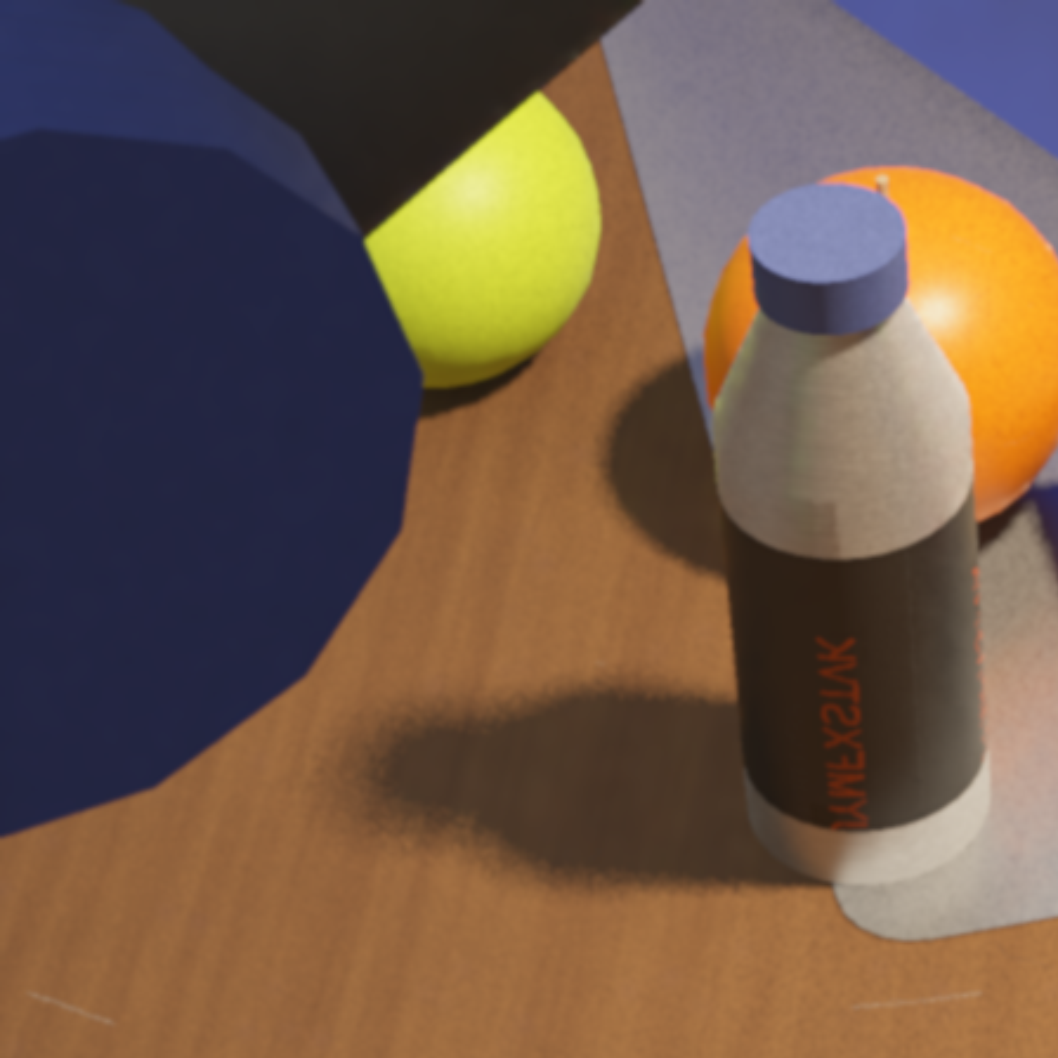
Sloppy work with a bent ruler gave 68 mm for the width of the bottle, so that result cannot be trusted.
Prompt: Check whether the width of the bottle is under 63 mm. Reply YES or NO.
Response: YES

